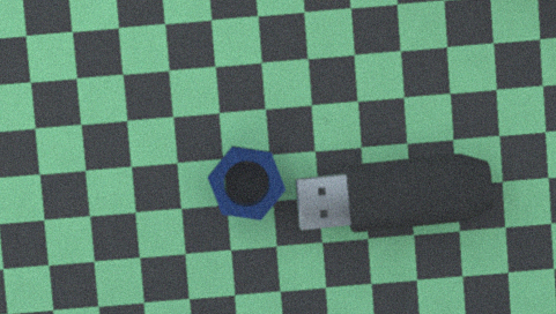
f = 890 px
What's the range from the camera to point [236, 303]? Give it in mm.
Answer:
215 millimetres
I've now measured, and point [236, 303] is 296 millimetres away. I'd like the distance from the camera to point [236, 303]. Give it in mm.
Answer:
296 millimetres
